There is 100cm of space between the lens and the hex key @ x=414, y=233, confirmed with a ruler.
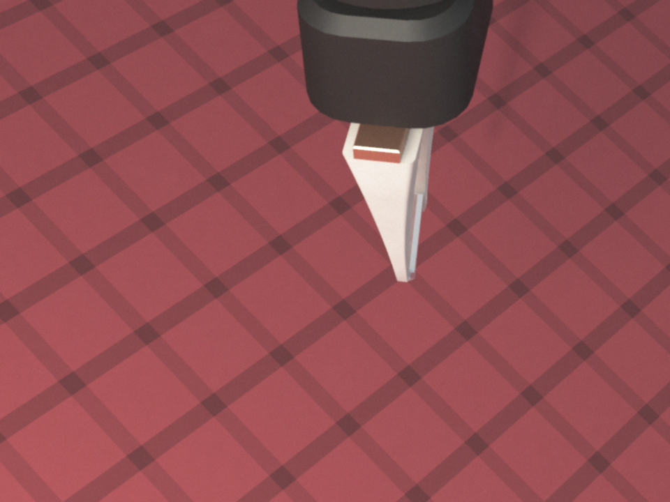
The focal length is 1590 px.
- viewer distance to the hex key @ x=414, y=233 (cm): 100
